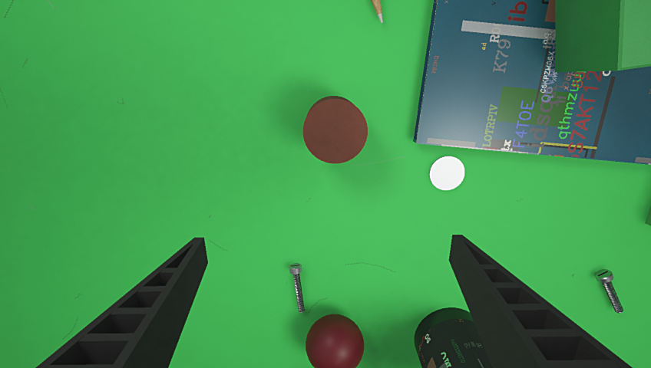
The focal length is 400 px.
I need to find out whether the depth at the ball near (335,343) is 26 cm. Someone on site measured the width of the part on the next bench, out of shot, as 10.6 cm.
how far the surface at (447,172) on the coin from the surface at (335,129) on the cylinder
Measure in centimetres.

9.5 cm

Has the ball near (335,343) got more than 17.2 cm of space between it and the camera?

yes

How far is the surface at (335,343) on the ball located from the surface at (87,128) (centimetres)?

22.3 cm

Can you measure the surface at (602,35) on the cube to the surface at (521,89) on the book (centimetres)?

5.6 cm

